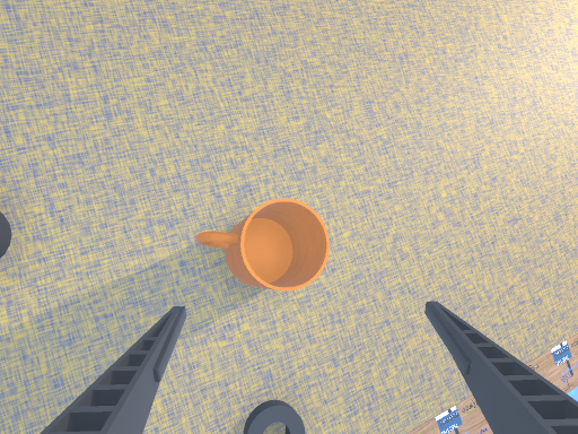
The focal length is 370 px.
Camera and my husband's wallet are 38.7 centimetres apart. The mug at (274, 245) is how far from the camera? 44.3 centimetres
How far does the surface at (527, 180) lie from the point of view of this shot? 58.5 centimetres
